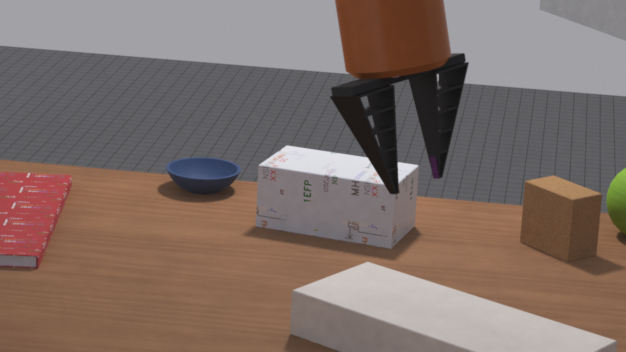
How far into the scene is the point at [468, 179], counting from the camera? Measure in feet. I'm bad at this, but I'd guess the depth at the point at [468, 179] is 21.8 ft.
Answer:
Looks like 17.1 ft.
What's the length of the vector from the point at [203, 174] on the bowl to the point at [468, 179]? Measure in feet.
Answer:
~10.6 ft
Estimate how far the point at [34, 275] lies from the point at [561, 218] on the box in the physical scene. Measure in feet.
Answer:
Somewhere around 1.6 ft.
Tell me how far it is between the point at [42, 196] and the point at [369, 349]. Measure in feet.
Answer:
Around 1.5 ft, point to point.
